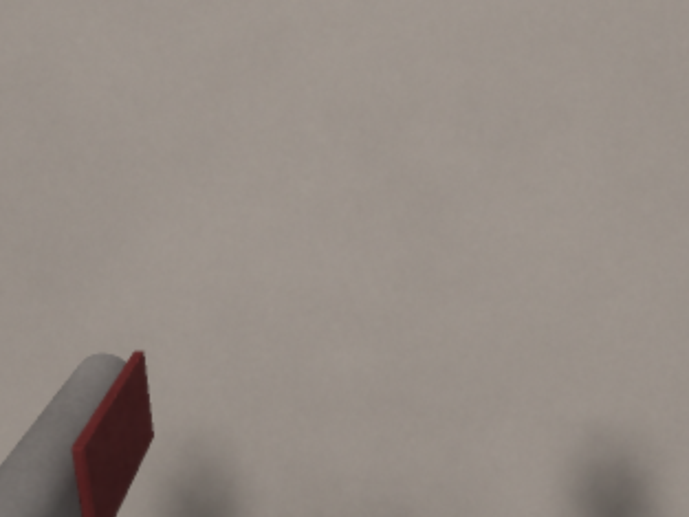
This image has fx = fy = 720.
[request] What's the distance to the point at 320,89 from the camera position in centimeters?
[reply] About 21.6 cm from the camera.
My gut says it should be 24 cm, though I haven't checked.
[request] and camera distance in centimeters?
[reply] I'd say 21.6 cm.
